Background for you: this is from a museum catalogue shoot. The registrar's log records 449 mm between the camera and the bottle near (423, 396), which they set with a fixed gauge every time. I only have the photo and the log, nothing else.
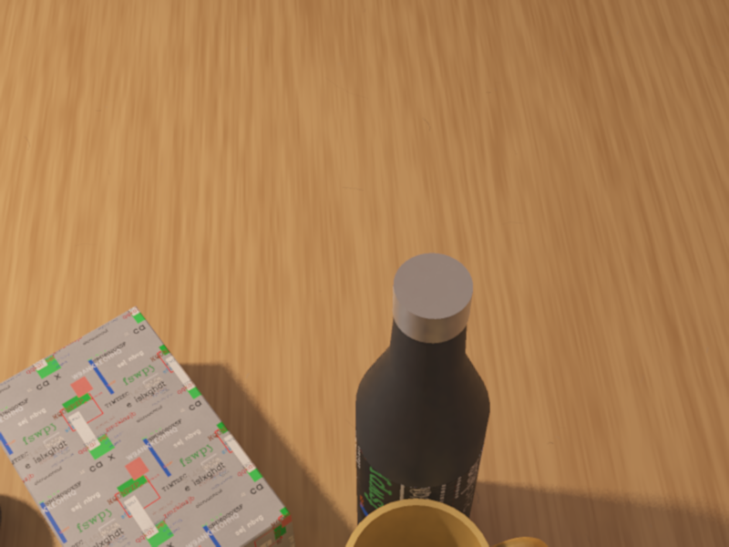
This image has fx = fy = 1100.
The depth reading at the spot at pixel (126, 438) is 561 mm.
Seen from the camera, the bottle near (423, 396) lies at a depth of 449 mm.
